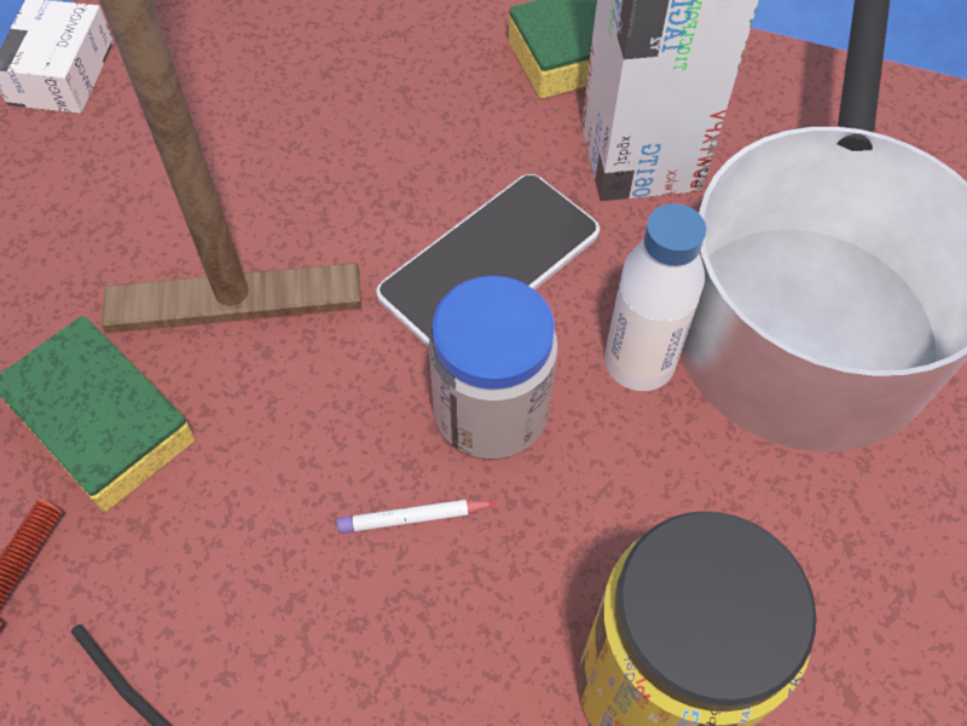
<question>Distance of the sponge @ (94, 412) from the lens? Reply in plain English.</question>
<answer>The depth is 577 mm.</answer>
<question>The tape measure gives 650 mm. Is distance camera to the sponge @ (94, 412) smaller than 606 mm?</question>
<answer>no</answer>
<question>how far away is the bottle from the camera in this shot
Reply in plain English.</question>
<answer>The camera is 606 mm from the bottle.</answer>
